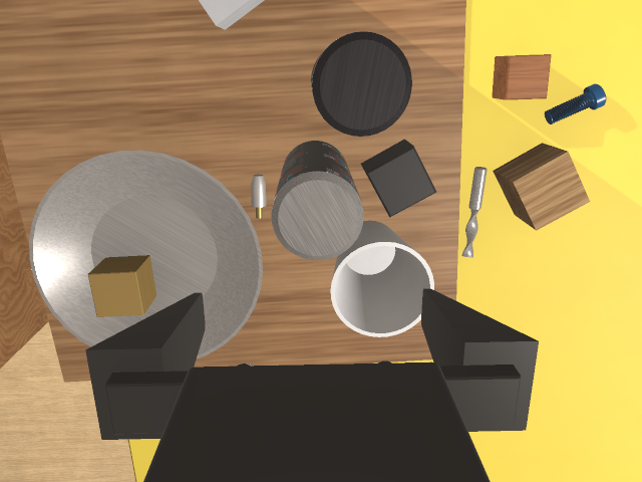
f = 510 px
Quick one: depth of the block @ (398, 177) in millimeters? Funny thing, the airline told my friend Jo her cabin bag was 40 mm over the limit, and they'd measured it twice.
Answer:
The depth is 376 mm.
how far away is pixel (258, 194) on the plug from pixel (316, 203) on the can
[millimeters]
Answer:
Roughly 132 mm.
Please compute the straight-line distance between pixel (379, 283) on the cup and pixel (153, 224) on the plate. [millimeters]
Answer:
Just about 194 mm.
